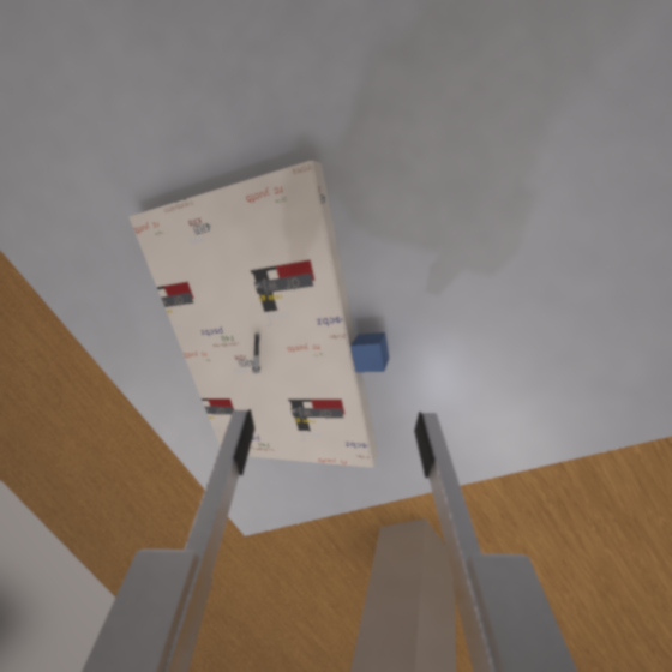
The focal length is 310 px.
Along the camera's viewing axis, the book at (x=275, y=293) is 8.3 in out.
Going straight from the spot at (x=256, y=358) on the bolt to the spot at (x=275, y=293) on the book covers 2.1 in.
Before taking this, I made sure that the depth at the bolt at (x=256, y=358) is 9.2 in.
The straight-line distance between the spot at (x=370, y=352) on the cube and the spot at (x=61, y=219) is 11.6 in.
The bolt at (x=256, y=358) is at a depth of 9.2 in.
